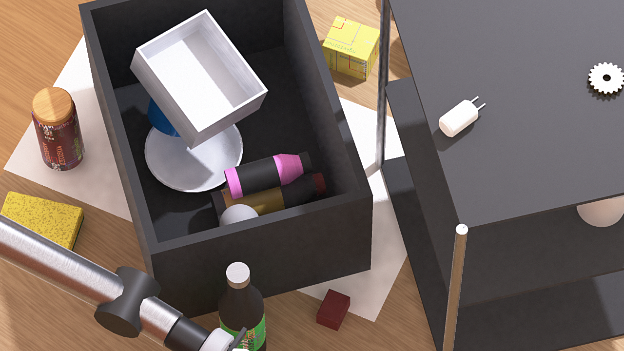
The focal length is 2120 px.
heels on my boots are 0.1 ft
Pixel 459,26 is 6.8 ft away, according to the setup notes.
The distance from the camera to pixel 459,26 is 6.8 ft.
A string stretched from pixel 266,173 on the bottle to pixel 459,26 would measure 1.1 ft.
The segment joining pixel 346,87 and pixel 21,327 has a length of 1.5 ft.
